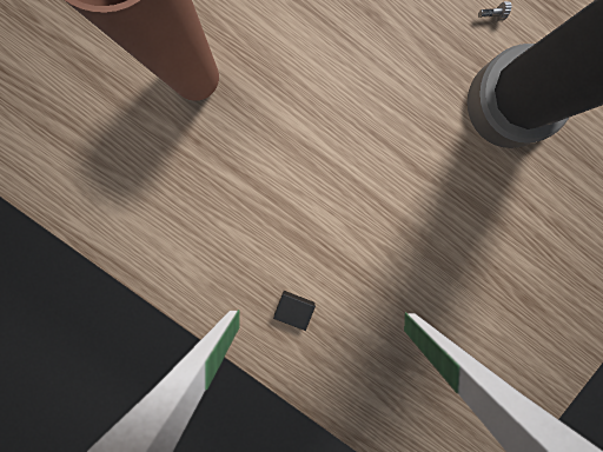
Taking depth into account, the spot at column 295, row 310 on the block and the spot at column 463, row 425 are 0.214 metres apart.
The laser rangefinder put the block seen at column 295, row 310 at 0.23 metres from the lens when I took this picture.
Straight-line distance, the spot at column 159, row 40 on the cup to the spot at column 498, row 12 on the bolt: 0.296 metres.
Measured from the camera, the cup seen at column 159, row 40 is 0.15 metres away.
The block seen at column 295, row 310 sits 0.23 metres from the camera.
